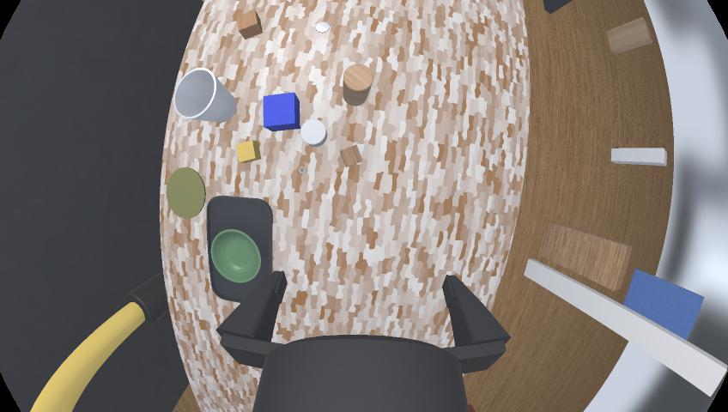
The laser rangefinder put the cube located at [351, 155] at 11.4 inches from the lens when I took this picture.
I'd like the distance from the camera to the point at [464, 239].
13.4 inches
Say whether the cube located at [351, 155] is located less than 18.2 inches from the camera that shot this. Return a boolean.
true
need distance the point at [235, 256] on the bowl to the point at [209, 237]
1.9 inches
